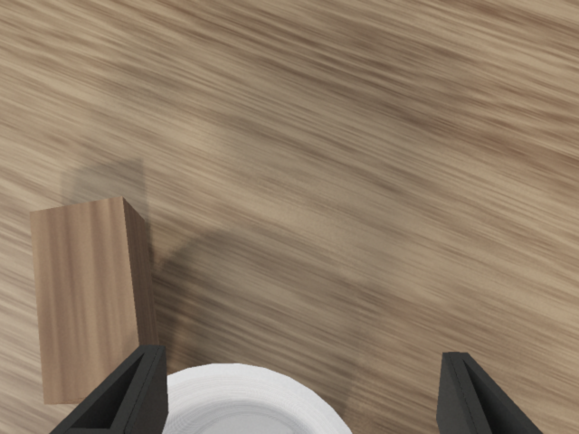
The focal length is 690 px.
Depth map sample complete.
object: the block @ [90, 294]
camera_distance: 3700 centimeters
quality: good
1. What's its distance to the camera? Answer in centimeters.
That 3700 centimeters doesn't fit this picture. I'd estimate 24.5 centimeters.
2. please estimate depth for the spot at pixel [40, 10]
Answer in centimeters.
31.3 centimeters
